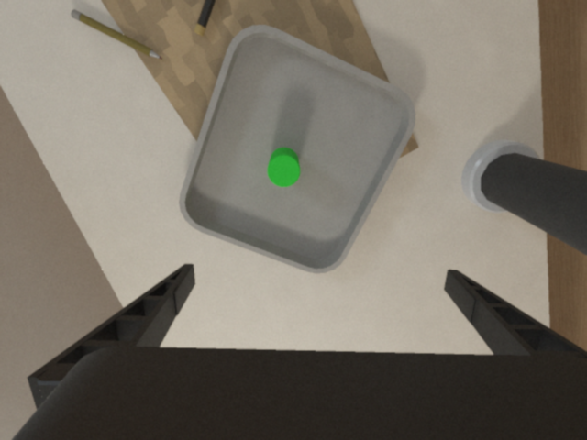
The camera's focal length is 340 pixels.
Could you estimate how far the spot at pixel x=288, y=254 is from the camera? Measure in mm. The camera is 454 mm from the spot at pixel x=288, y=254.
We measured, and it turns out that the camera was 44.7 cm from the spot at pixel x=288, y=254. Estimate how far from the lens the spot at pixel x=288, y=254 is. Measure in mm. The depth is 447 mm.
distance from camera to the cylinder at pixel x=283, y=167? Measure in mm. 365 mm.
